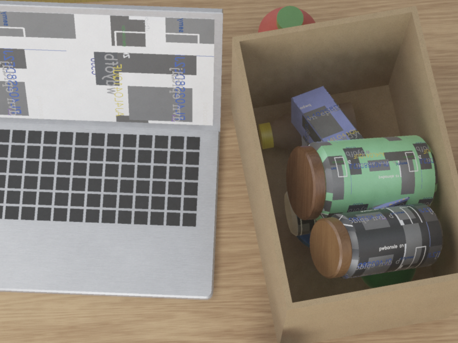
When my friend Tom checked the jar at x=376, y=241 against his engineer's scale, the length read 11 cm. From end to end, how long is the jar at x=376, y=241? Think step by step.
Real size ≈ 11.0 cm, as given
Answer: 11.0 cm
